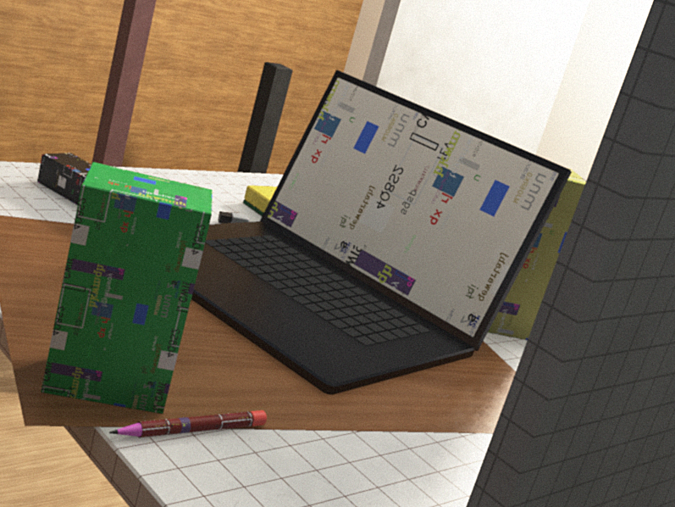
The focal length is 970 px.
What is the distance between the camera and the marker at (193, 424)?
75.4 cm.
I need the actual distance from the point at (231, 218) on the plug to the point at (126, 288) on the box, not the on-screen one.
51 cm.
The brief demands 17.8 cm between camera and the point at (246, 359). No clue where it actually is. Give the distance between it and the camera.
90.3 cm.
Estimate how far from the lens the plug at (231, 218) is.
123.7 cm.
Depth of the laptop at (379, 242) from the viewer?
114.7 cm.
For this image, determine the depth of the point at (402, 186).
114.6 cm.
